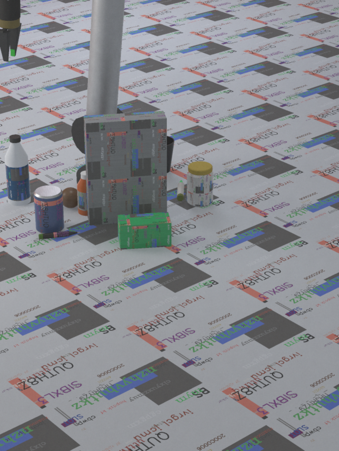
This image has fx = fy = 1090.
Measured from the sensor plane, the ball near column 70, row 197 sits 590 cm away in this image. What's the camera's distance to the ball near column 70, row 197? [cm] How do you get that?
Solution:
Depth = 590.0 cm (your figure)
So the depth is 590.0 cm.
